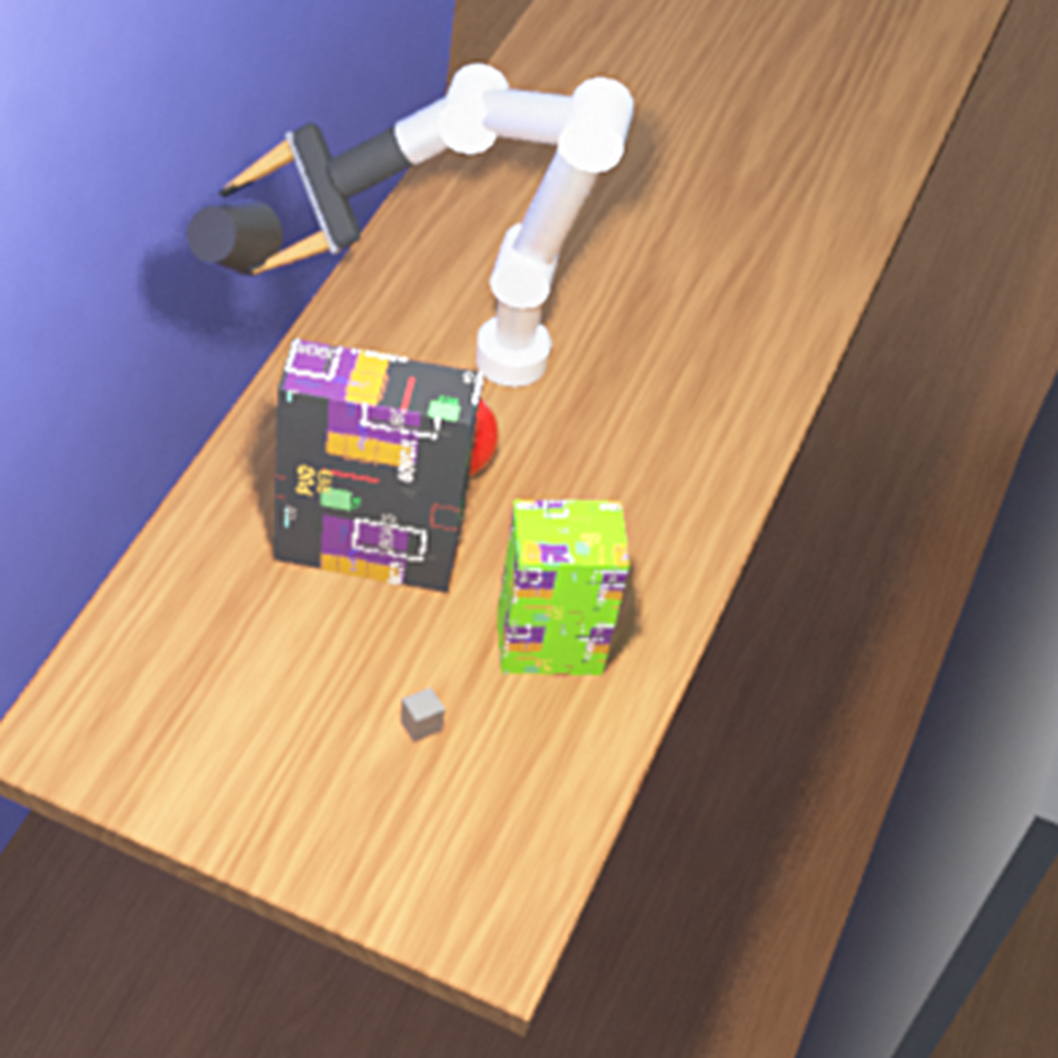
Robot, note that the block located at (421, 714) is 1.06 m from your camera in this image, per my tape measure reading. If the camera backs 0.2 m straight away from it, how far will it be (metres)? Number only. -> 1.26
